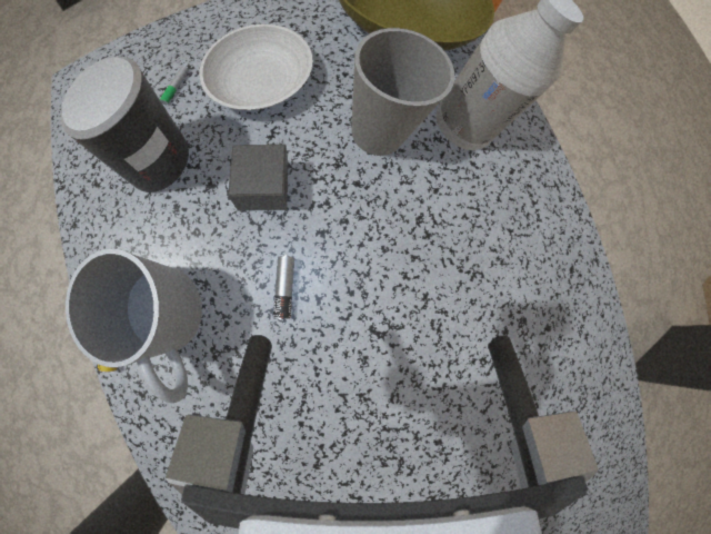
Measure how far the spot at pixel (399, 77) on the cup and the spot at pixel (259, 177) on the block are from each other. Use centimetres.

About 14.4 cm apart.

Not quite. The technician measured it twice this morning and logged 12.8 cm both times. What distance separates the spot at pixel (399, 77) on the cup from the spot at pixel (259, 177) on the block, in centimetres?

Straight line: 12.8 cm.

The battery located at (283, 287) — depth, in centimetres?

The camera is 24.6 cm from the battery located at (283, 287).

